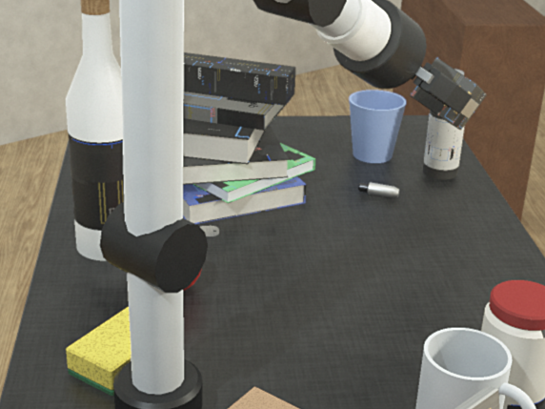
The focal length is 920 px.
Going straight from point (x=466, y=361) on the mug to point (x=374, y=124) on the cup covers 53.3cm.
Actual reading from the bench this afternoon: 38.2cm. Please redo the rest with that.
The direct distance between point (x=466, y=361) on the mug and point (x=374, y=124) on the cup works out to 38.2cm.
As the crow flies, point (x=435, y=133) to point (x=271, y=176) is 18.1cm.
